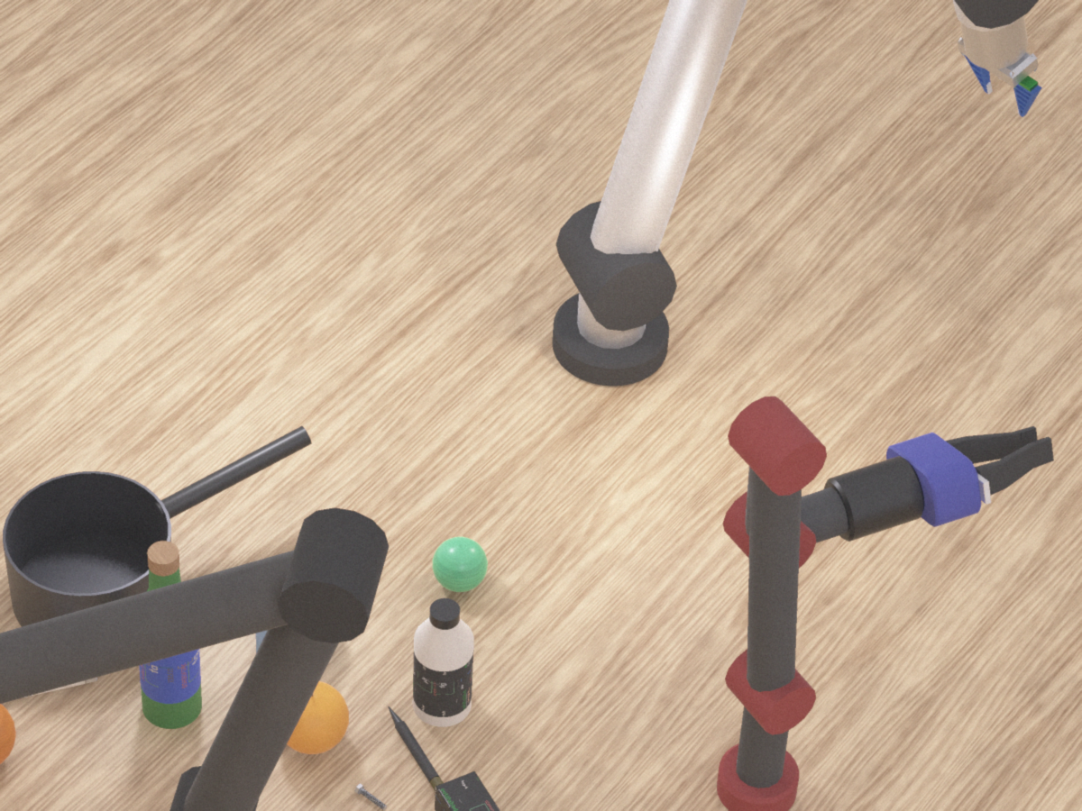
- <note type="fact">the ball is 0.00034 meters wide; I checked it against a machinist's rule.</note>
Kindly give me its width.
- About 0.06 meters, going by the photo. Is 0.00034 meters a typo?
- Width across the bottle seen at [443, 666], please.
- about 0.06 meters
